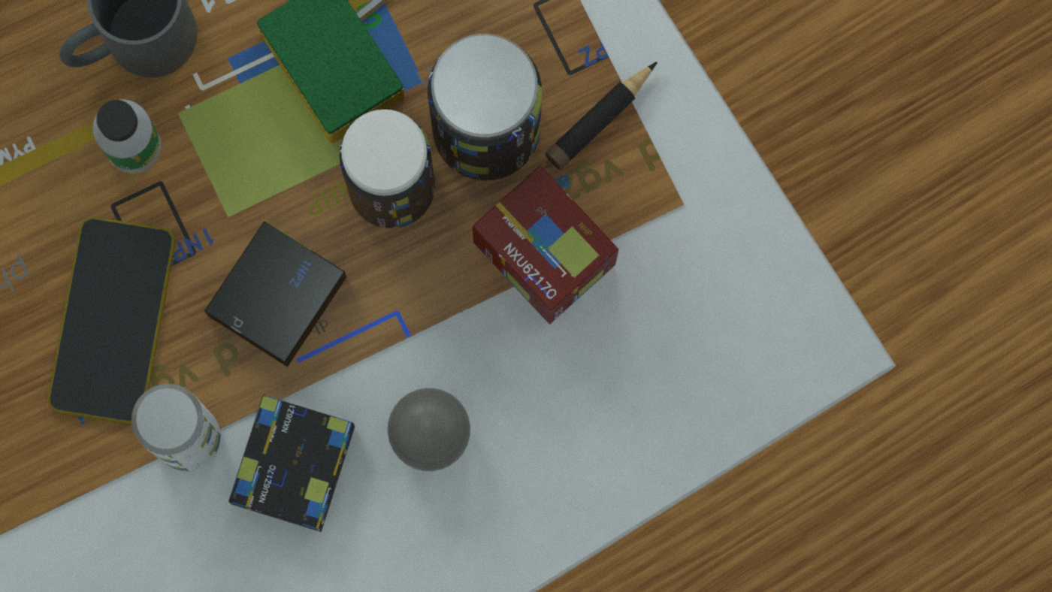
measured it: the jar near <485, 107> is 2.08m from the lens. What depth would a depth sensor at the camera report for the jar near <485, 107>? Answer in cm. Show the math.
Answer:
Depth = 208.0 cm, as given
Answer: 208.0 cm
